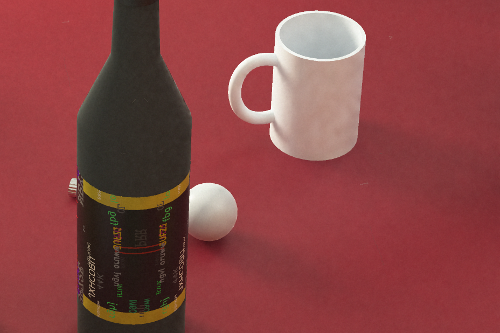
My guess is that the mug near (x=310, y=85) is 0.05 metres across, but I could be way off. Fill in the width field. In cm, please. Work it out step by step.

Distance ≈ 176.4 cm
Edges: (231, 78), (361, 89)
Size in the image = √((361 − 231)² + (89 − 78)²) = 130 px
Focal length ≈ 2290 px
Real size = distance × size in the image ÷ focal length = 176.4 × 130 ÷ 2290 = 10.0 cm
